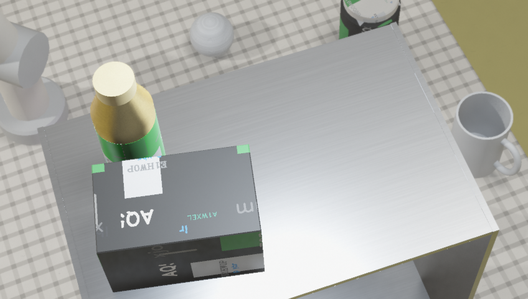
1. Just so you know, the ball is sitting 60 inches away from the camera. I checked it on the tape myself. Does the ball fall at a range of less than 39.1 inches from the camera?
no
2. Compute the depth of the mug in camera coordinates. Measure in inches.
57.6
